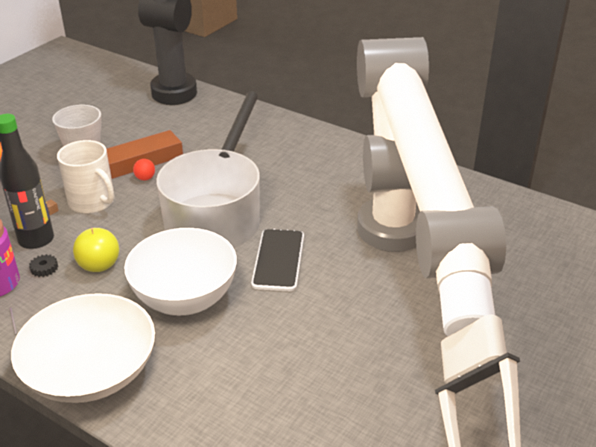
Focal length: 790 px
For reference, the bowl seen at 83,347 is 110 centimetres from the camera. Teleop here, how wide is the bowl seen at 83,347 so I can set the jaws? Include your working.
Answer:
Depth = 110.0 cm (your figure)
Opposite edges: (14, 368), (153, 328)
Size in the image = √((153 − 14)² + (368 − 328)²) = 145 px
Actual size = depth × size in the image ÷ focal length = 110.0 × 145 ÷ 790 = 20.2 cm
